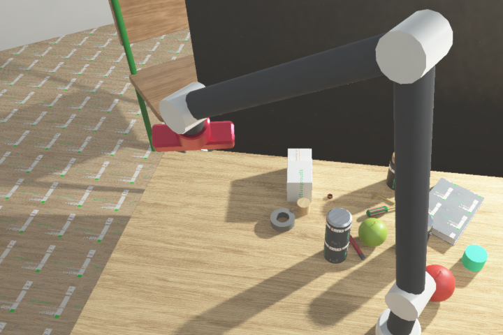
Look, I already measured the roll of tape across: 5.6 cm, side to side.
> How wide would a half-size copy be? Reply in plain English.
Going by the figure you gave, it's 2.8 cm.
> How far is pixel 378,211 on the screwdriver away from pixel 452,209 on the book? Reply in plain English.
The segment joining pixel 378,211 on the screwdriver and pixel 452,209 on the book has a length of 17.9 cm.
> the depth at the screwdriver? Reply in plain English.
Relative to the camera, the screwdriver sits at a depth of 110.4 cm.
